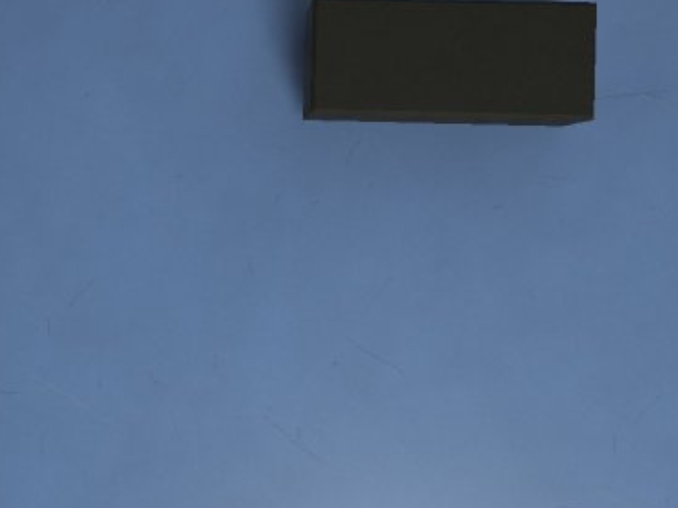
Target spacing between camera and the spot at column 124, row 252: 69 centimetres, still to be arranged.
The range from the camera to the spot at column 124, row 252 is 29.3 centimetres.
